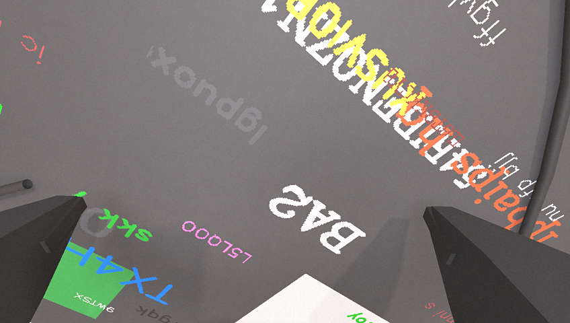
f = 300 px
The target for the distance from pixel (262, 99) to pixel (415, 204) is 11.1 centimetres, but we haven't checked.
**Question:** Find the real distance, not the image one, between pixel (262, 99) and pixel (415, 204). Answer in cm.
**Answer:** 6.4

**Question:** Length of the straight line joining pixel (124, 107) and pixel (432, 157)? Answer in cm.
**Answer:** 9.5

